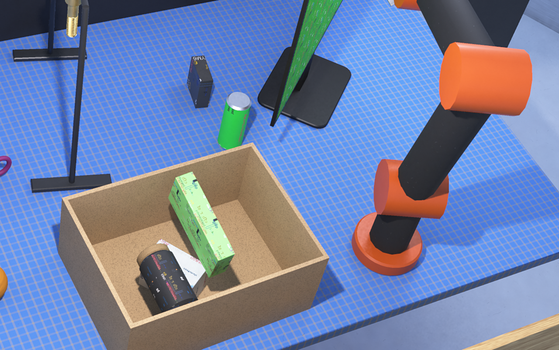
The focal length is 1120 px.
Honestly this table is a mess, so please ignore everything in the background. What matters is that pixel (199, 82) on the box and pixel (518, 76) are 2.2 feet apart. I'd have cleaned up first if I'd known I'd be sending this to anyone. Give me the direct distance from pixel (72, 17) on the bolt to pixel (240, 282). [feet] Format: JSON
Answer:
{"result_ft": 1.6}
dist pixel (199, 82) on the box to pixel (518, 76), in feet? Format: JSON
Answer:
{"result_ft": 2.2}
